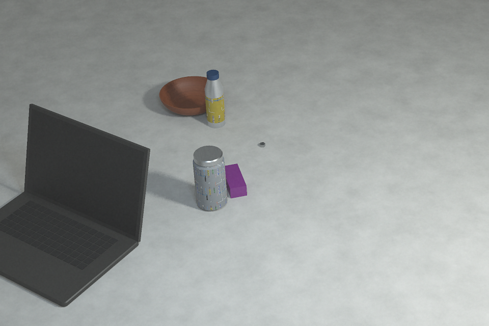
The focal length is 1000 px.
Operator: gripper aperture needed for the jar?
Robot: 0.07 meters.
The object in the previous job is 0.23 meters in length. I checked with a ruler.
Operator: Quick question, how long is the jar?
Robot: 0.15 meters.
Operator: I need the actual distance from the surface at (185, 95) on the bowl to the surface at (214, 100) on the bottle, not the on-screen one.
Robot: 0.19 meters.
